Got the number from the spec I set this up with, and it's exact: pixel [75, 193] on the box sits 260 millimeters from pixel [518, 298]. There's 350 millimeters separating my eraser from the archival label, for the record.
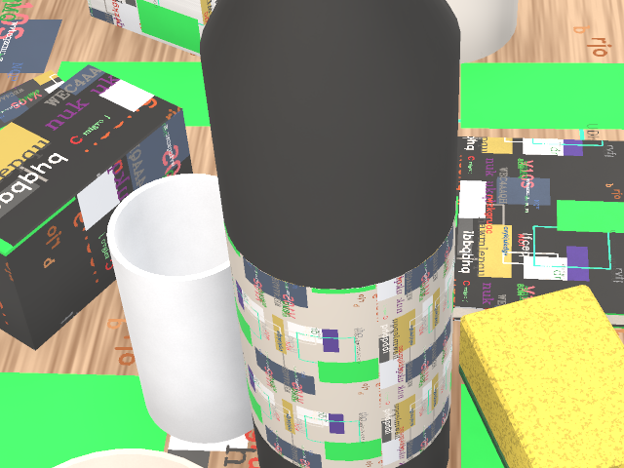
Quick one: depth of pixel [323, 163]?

504 millimeters

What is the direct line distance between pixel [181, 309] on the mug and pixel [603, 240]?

284 millimeters

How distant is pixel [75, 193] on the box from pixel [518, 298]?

260 millimeters

